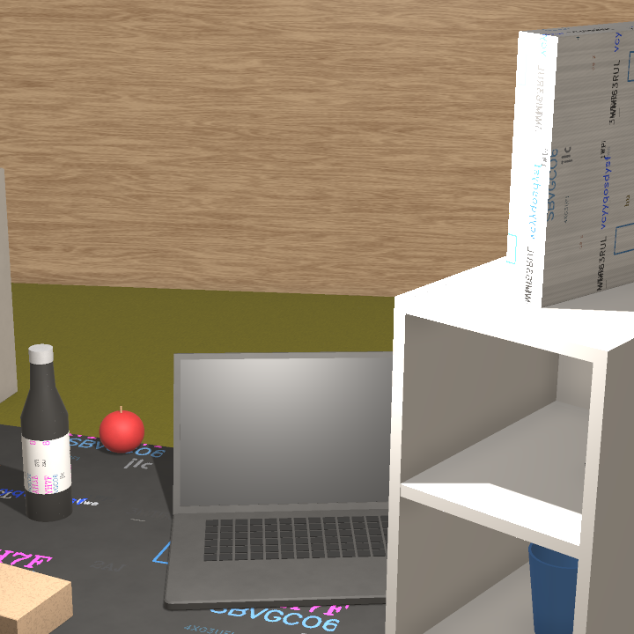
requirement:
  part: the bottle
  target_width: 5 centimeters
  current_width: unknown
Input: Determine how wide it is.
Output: about 6 centimeters
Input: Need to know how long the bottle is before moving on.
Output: about 24 centimeters
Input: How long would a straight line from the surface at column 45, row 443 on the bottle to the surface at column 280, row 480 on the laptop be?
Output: about 31 centimeters
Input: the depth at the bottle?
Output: about 182 centimeters
